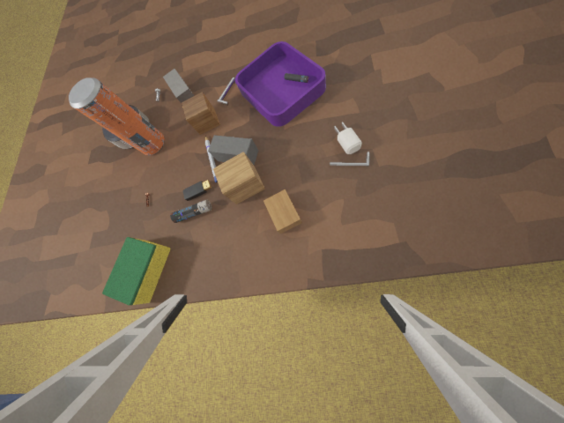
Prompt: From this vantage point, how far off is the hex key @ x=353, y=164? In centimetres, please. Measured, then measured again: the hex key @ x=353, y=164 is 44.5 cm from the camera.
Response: 44.5

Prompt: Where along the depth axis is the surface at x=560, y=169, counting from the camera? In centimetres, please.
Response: 36.4

